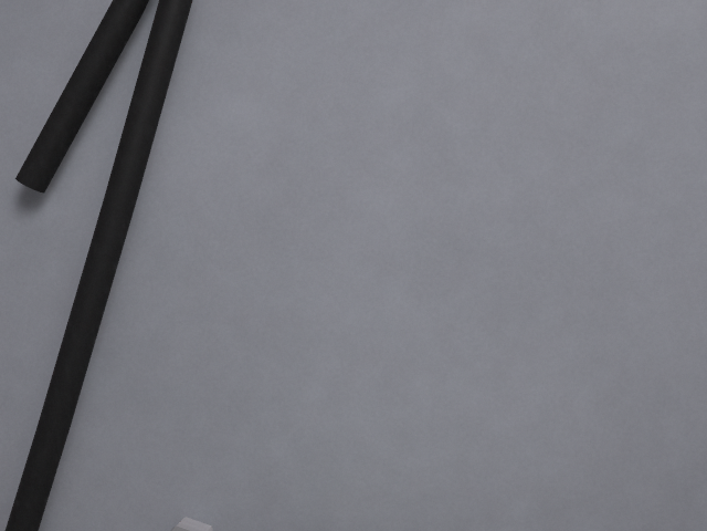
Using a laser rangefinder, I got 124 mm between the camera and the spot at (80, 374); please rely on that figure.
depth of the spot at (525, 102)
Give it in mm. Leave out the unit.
119
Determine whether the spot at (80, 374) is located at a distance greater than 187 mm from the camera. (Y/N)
N
